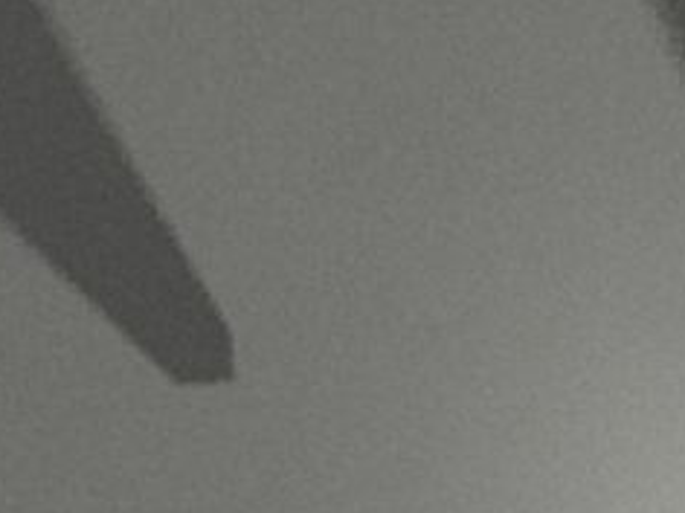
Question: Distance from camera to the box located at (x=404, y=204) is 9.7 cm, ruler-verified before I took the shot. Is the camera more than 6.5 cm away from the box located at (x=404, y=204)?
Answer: Yes.

